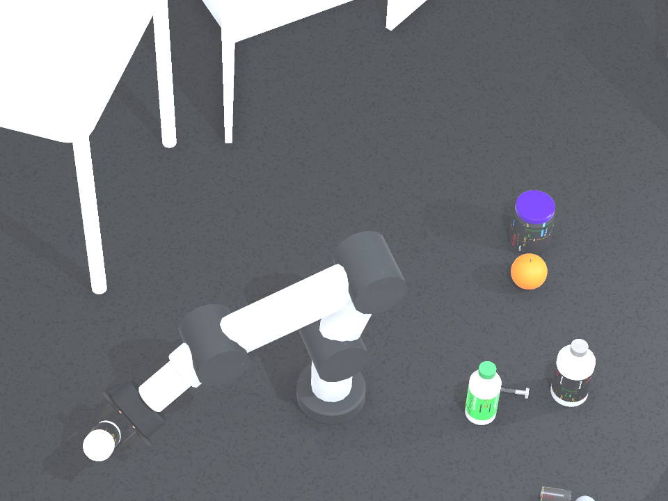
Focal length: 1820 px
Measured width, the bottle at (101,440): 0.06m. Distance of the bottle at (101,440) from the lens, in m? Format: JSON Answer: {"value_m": 3.75}
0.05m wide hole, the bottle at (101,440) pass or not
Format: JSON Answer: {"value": false}
